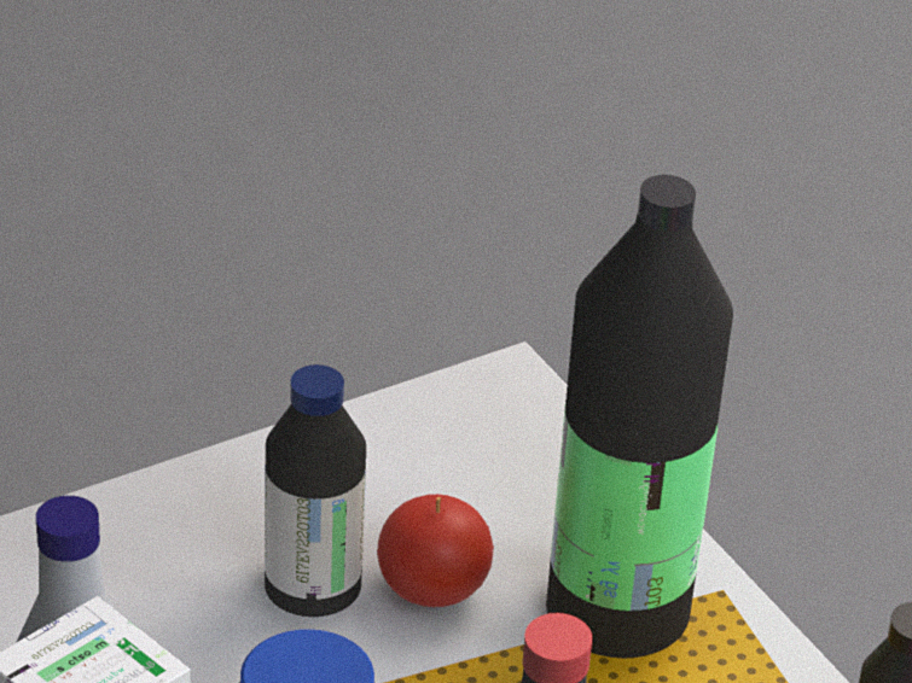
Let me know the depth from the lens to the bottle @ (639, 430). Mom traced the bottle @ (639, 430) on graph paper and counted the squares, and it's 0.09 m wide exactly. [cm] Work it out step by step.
Actual span = 9.0 cm (from the question)
Edge pixels: (564, 408), (717, 423)
Span in pixels = sqrt((717 - 564)^2 + (423 - 408)^2) = 154 px
Focal length: about 2800 px
Distance = focal length * actual span / span in pixels = 2800 * 9.0 / 154 = 163.6 cm
